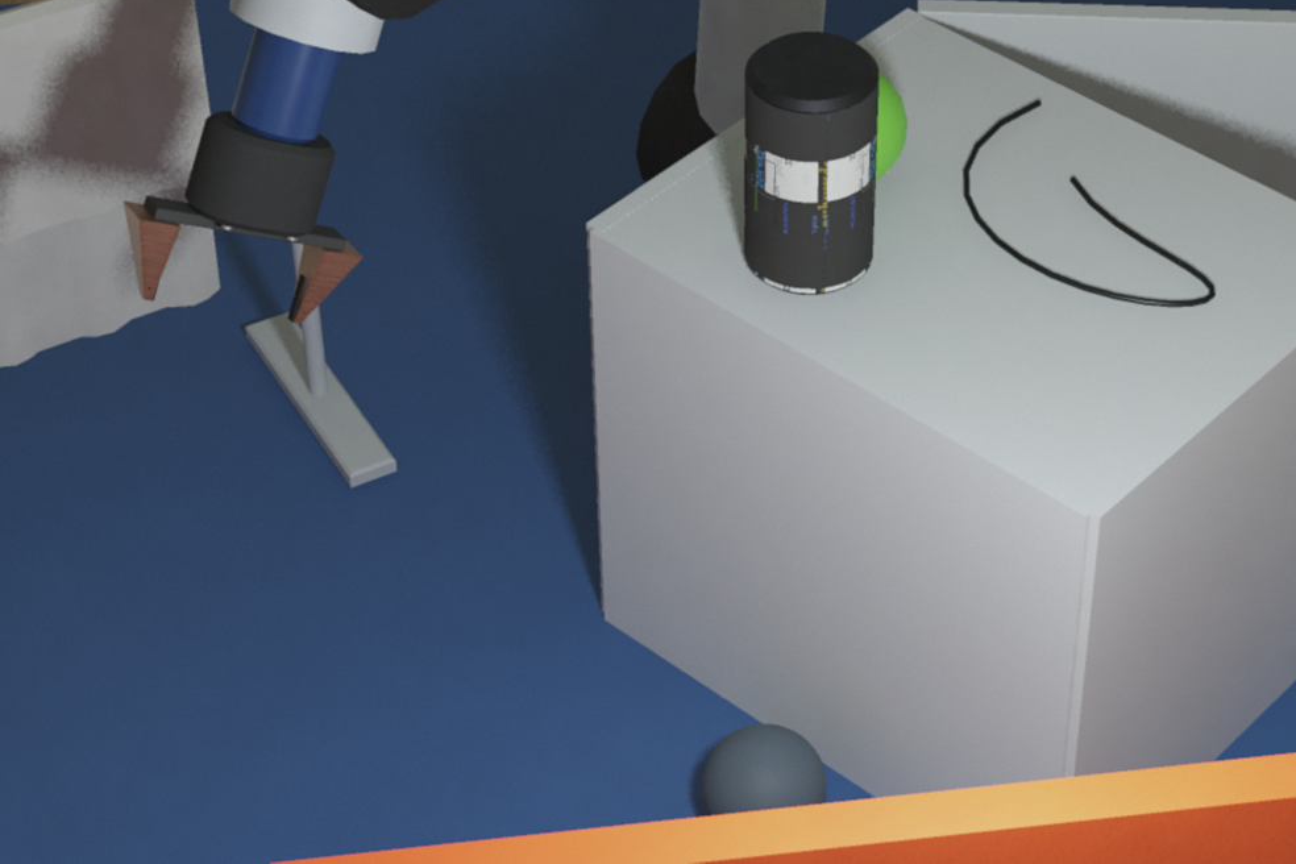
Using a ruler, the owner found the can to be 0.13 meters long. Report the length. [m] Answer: 0.13 meters
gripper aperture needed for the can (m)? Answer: 0.06 meters
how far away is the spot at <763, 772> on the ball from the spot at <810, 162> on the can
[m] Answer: 0.33 meters
